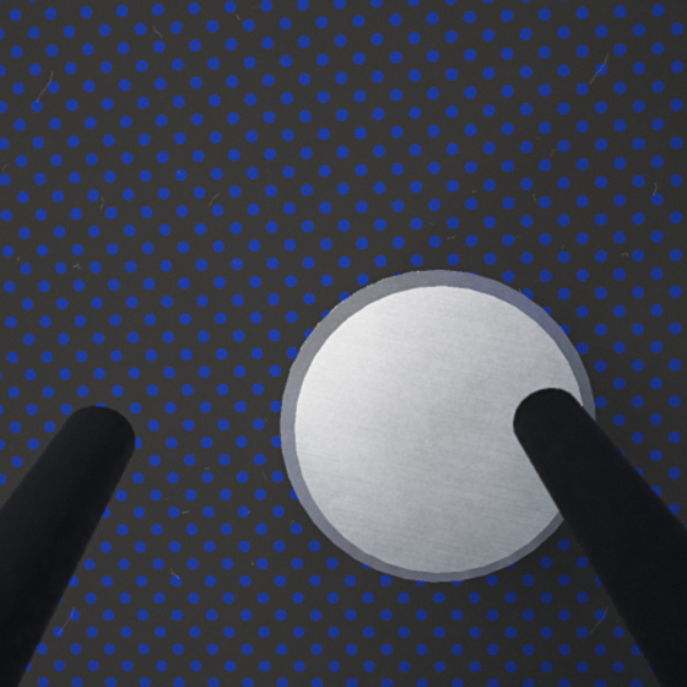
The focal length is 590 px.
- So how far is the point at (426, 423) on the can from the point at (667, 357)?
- 0.156 m.
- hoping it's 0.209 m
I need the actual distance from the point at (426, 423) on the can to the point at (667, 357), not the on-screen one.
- 0.156 m.
